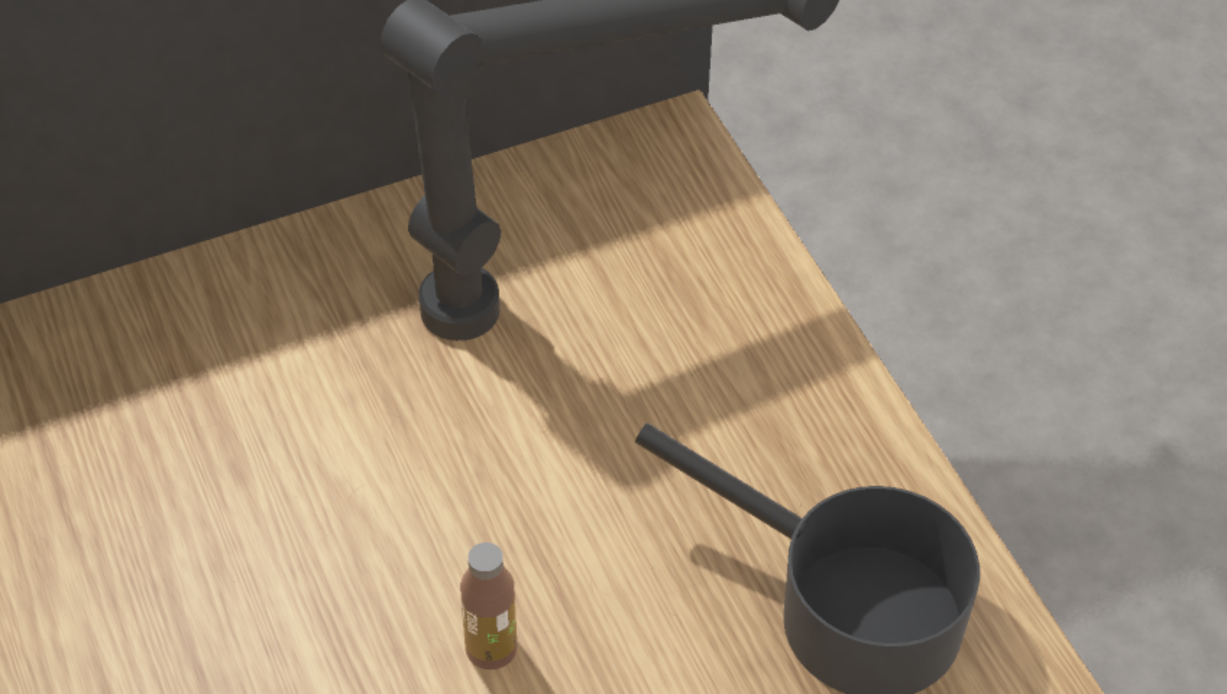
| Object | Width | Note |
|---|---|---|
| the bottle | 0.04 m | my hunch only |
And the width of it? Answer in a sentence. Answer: The physical width of the bottle comes out to 0.05 m.
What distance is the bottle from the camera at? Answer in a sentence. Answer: The range from the camera to the bottle is 1.87 m.
